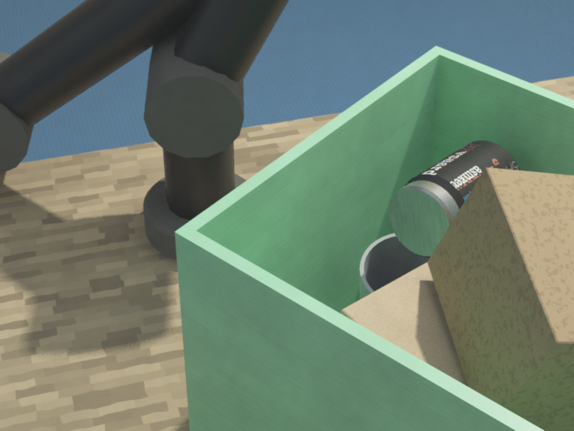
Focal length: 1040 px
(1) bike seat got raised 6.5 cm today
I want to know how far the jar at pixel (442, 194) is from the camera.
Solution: ~73.3 cm
